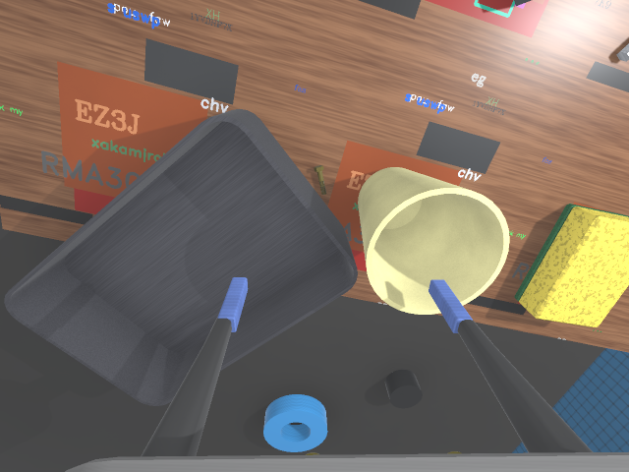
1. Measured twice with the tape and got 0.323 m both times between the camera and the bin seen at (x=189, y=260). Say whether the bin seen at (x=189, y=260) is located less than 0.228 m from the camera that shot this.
No.
